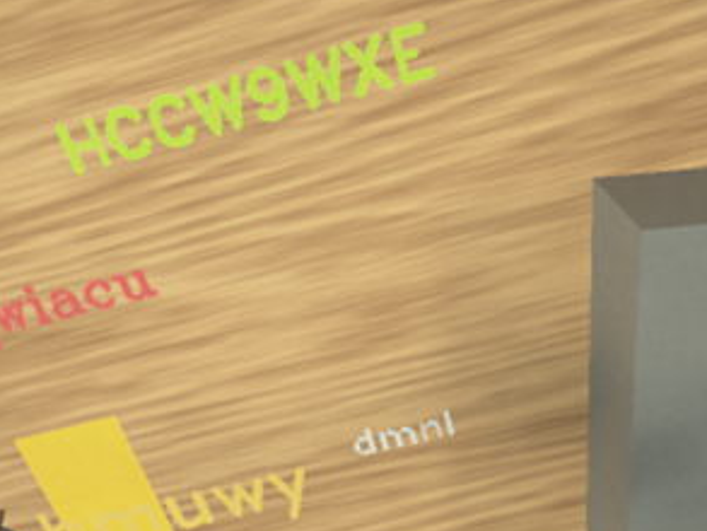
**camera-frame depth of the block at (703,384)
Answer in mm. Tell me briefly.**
Estimated at 120 mm.

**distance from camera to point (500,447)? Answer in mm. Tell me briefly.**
Depth: 158 mm.

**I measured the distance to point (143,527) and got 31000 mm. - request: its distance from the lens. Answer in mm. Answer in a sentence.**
Roughly 170 mm. The 31000 mm figure must have the wrong number or unit.

